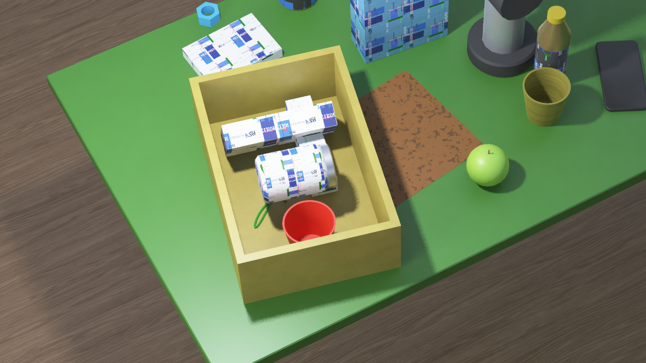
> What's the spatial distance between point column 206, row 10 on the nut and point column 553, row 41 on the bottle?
0.64 m
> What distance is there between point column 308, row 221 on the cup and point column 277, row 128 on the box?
0.17 m
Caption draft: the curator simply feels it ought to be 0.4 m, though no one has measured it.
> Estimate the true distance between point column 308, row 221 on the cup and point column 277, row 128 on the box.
0.17 m
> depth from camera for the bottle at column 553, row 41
2.64 m
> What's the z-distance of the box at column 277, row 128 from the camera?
2.61 m
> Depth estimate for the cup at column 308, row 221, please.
2.56 m
